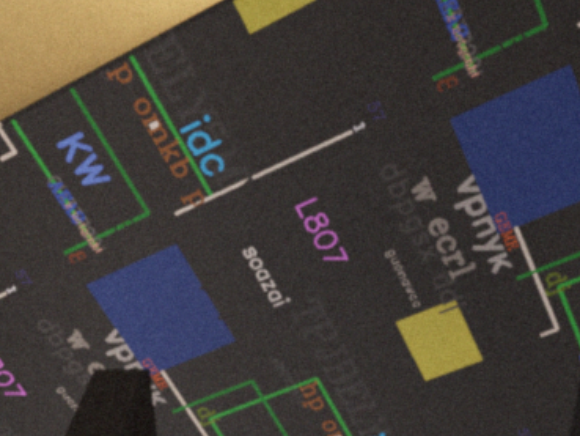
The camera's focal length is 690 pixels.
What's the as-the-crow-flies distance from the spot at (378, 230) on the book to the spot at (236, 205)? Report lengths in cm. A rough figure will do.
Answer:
about 3 cm
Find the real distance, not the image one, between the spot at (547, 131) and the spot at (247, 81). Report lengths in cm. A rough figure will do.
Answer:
about 6 cm
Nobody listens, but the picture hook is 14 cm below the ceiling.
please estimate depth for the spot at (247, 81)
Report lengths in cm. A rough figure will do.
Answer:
about 14 cm
